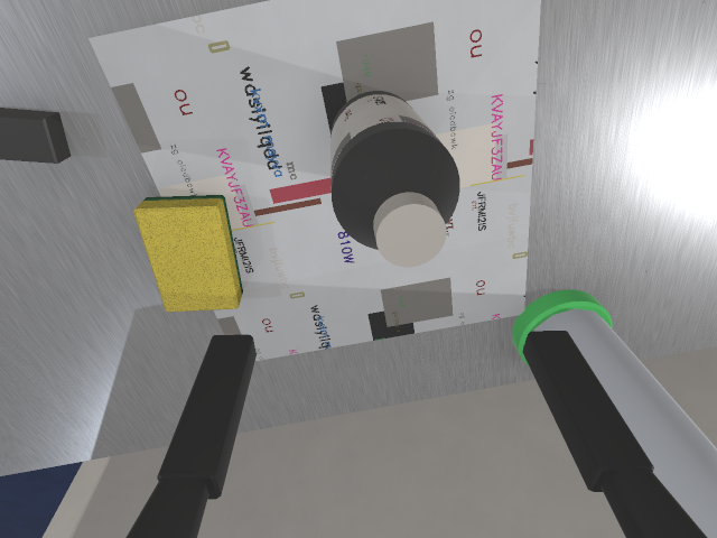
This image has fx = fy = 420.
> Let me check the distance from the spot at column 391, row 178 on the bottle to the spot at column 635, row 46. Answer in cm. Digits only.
23
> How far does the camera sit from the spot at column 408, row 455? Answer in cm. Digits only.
64.6
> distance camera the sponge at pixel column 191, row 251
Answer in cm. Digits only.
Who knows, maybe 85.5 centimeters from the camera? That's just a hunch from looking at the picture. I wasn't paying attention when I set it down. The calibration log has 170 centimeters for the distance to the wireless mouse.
31.9
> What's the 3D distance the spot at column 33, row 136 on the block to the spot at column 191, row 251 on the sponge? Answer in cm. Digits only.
12.2
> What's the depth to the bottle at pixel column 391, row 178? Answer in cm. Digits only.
18.7
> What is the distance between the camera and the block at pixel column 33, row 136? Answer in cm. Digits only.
27.4
